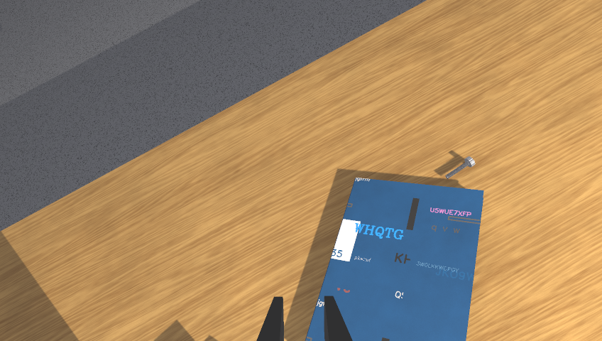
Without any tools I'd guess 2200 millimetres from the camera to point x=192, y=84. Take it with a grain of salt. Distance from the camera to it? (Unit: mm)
1823
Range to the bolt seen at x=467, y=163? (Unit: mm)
500
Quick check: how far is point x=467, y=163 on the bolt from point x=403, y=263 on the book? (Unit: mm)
145
